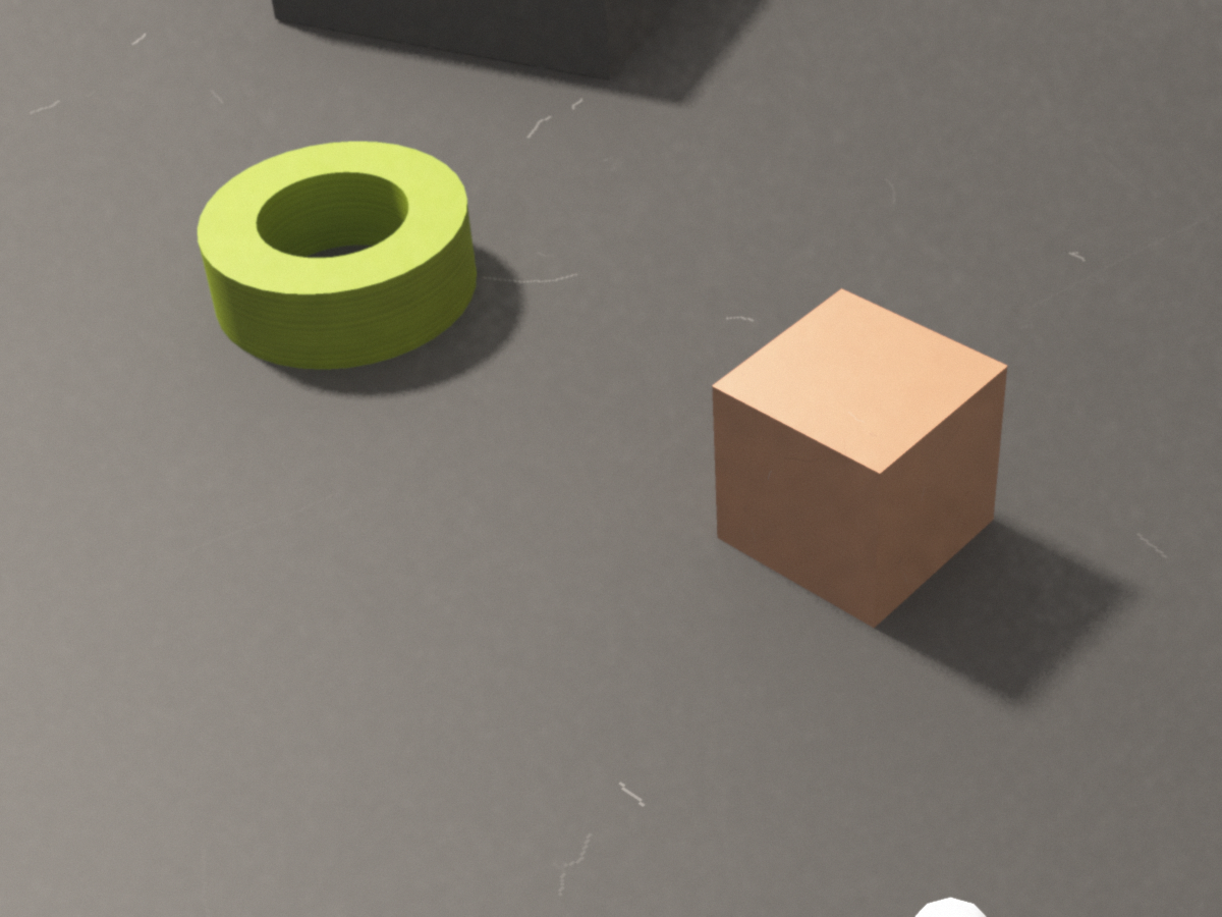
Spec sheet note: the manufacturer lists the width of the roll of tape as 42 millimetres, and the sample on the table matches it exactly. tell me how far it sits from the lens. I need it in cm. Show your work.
Real size ≈ 4.2 cm (given)
Opposite edges: (207, 277), (470, 233)
Size in the image = √((470 − 207)² + (277 − 233)²) = 267 px
Focal length ≈ 1960 px
Depth = focal length × real size ÷ size in the image = 1960 × 4.2 ÷ 267 = 30.8 cm
